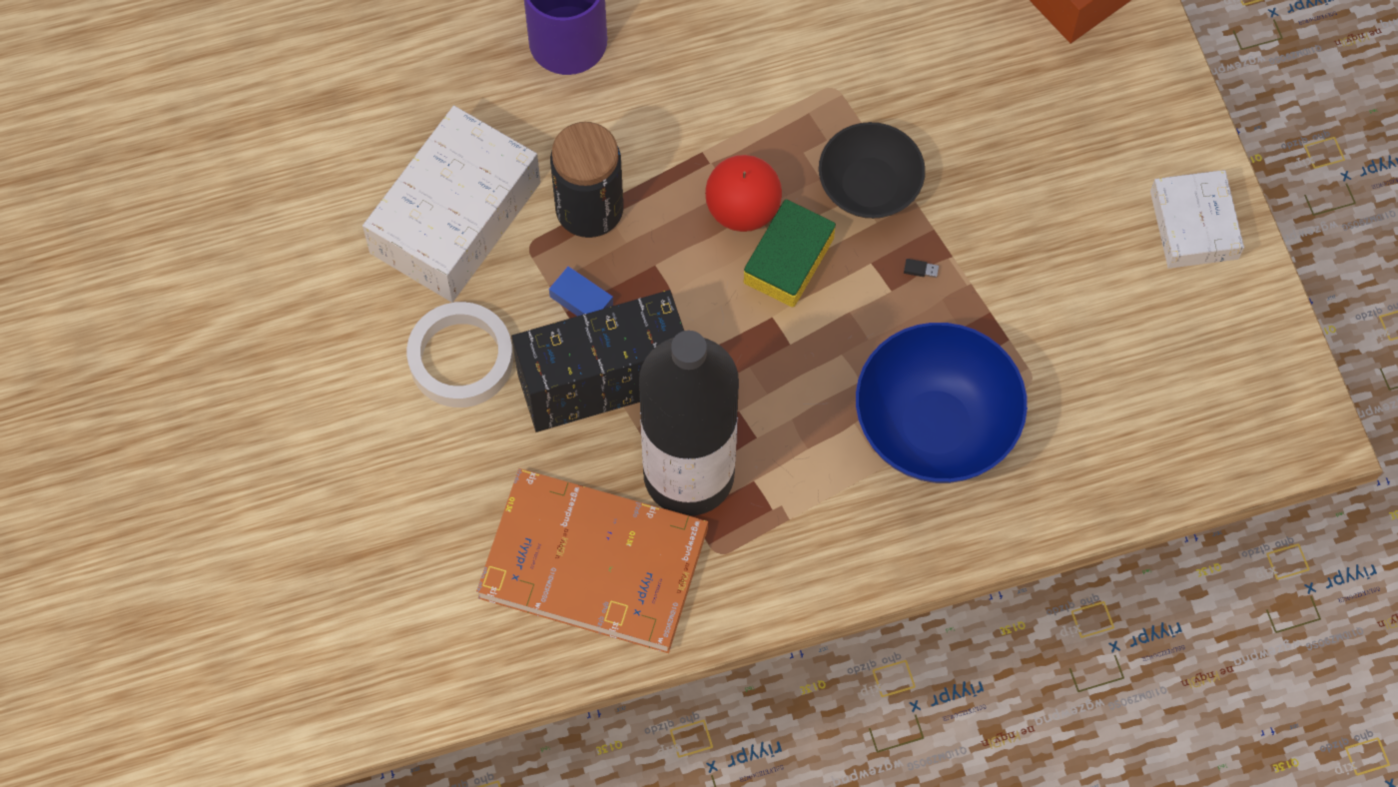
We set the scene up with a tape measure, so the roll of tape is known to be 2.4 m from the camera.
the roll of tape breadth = 0.1 m.
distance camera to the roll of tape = 2.4 m.
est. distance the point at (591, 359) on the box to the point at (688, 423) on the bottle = 0.19 m.
